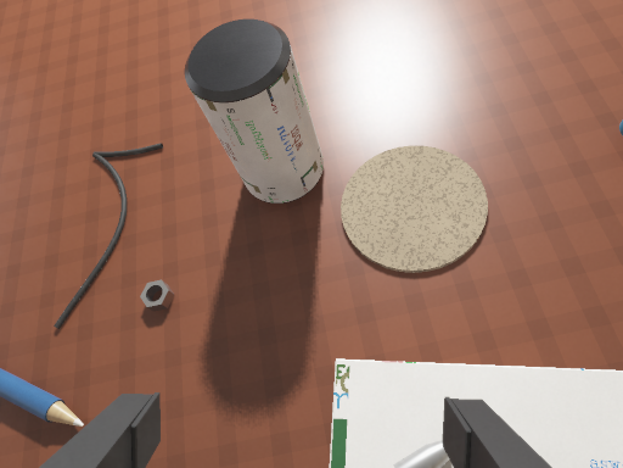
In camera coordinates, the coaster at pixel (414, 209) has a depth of 0.347 meters.
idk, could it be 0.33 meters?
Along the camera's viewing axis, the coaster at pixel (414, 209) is 0.347 meters out.
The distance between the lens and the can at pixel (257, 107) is 0.28 meters.
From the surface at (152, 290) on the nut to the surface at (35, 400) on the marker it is 0.103 meters.
